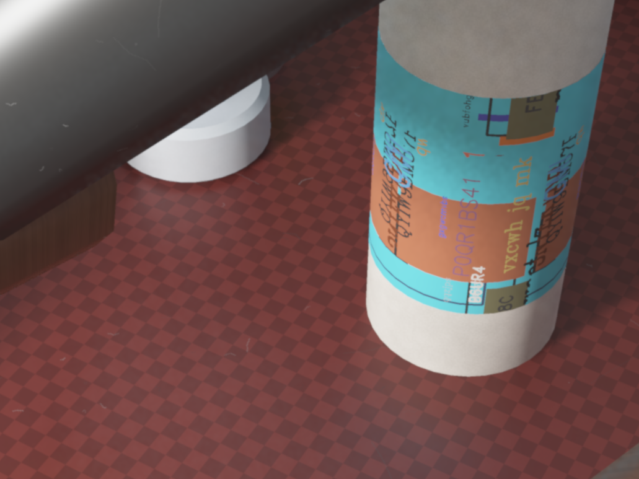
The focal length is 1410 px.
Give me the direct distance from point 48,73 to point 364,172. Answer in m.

0.445

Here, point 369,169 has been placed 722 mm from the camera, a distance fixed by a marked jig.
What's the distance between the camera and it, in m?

0.722

